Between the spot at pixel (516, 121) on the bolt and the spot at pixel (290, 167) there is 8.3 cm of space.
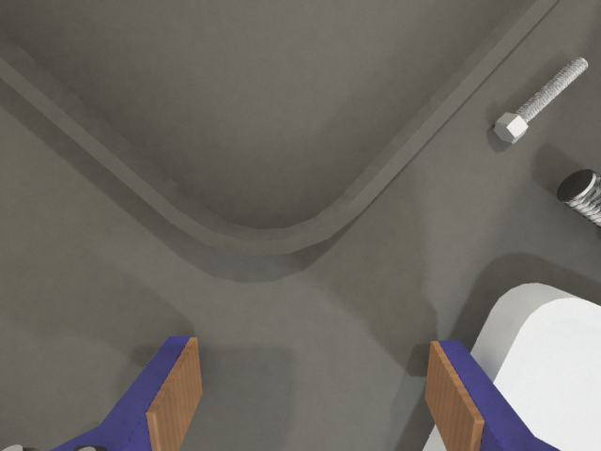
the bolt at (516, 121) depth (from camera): 12.5 cm
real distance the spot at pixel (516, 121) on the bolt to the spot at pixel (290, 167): 8.3 cm
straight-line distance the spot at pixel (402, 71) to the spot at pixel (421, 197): 4.7 cm
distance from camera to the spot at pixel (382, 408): 14.8 cm
